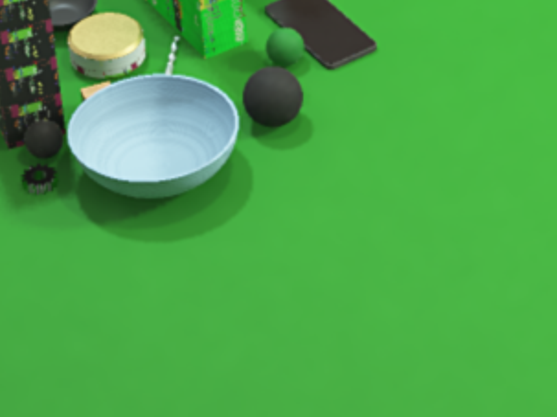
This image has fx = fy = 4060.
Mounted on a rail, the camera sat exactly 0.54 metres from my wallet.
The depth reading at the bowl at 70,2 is 4.66 metres.
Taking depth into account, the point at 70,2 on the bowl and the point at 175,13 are 0.14 metres apart.
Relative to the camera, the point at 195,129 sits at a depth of 4.45 metres.
